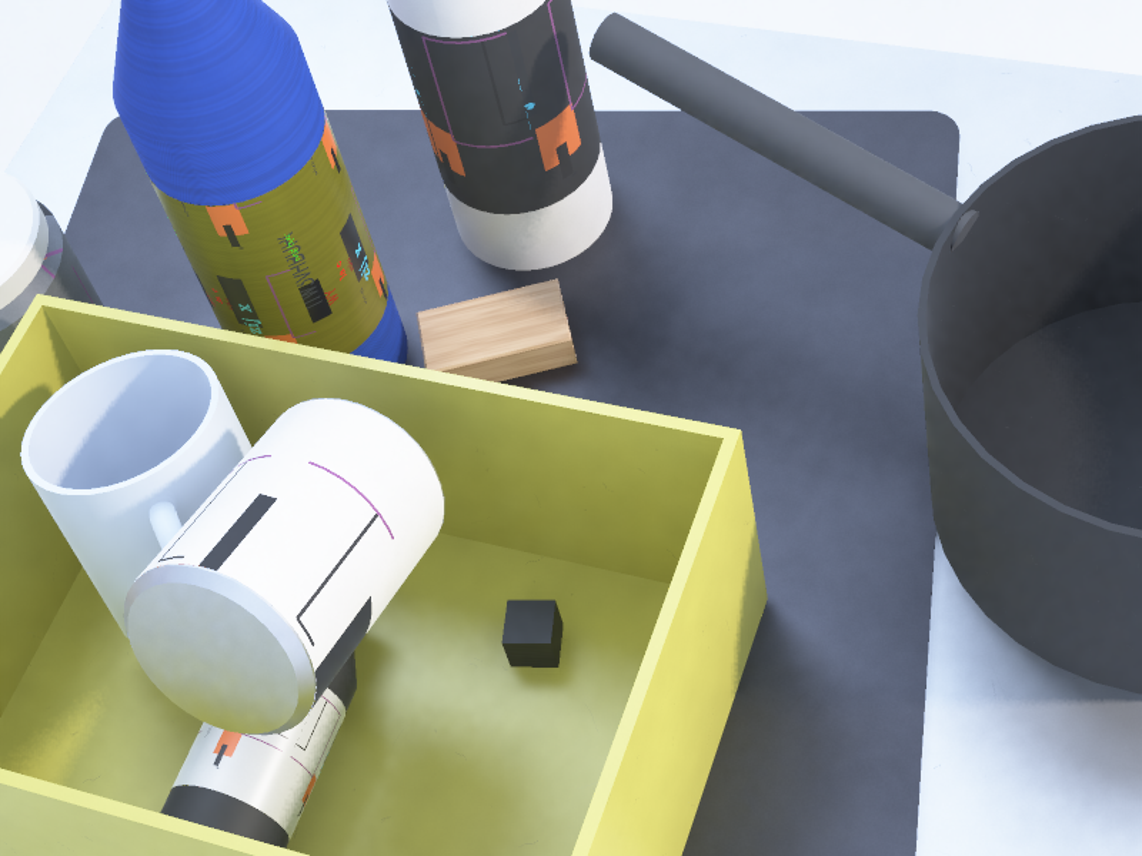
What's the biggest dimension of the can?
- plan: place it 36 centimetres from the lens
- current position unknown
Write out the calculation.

Distance from the camera: about 72.2 cm
Endpoints: (177, 705), (391, 421)
Size in the image = sqrt((391 - 177)^2 + (705 - 421)^2) = 356 px
Focal length: about 2030 px
True size = distance from the camera * size in the image / focal length = 72.2 * 356 / 2030 = 12.7 cm
